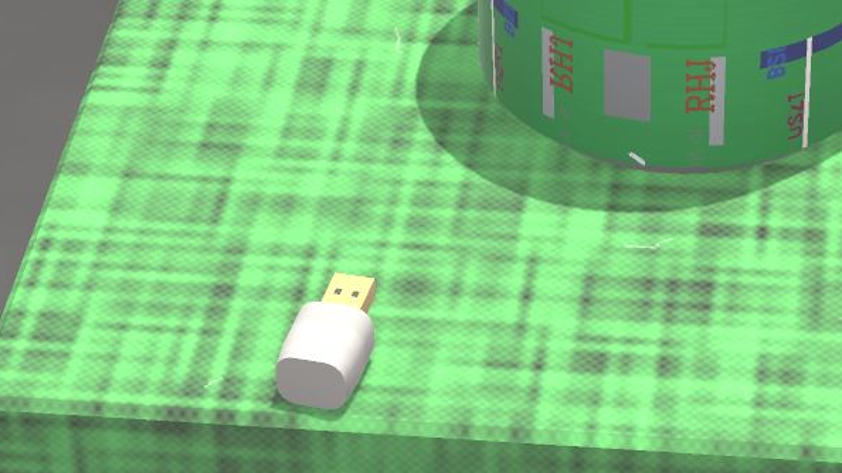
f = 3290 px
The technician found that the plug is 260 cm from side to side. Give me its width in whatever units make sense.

Roughly 1.6 cm. The 260 cm figure must have the wrong number or unit.

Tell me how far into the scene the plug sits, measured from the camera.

61.9 cm

